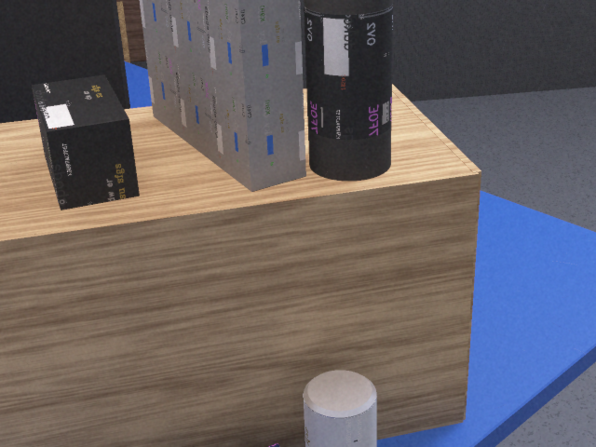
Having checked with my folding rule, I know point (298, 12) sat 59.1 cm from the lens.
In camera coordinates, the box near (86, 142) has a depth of 59.9 cm.
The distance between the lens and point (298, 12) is 59.1 cm.
